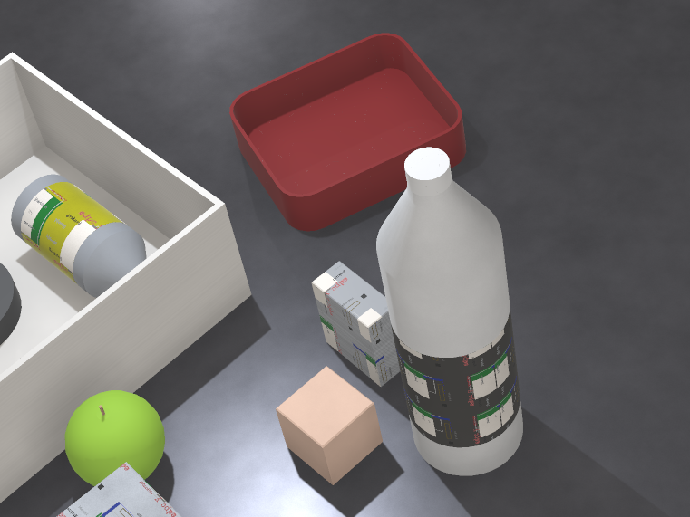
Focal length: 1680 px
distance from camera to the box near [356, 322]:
133.3 cm.
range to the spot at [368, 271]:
146.3 cm.
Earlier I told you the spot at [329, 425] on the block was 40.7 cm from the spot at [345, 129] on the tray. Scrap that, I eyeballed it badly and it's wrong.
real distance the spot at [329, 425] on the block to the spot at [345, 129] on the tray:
37.4 cm.
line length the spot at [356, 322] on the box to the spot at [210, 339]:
16.4 cm.
